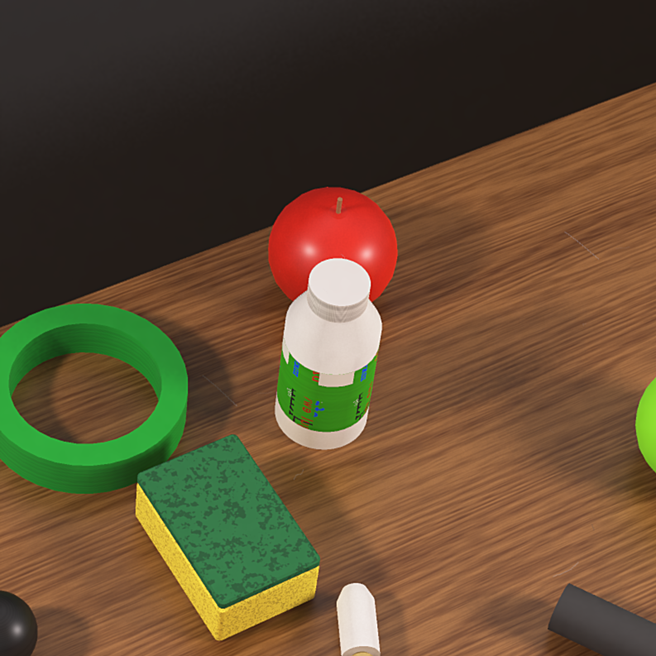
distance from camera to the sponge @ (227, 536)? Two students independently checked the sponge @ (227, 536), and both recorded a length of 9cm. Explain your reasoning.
Real size = 9.0 cm (as stated)
Endpoints: (177, 457), (277, 614)
Size in the image = sqrt((277 - 177)**2 + (614 - 457)**2) = 186 px
Focal length ~ 2650 px
Depth = focal length * real size / size in the image = 2650 * 9.0 / 186 = 128.2 cm
